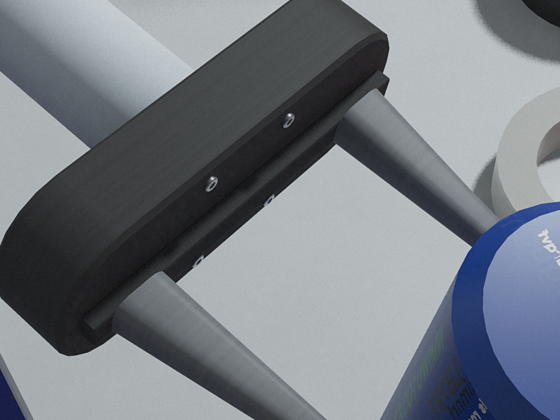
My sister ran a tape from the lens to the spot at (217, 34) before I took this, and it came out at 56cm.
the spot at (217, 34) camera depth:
56cm
